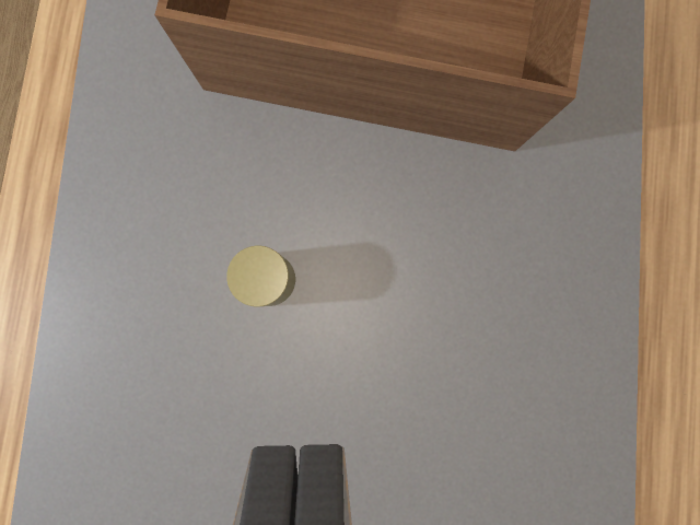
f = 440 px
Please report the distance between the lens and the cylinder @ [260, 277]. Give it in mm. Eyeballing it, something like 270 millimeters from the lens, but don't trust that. 242
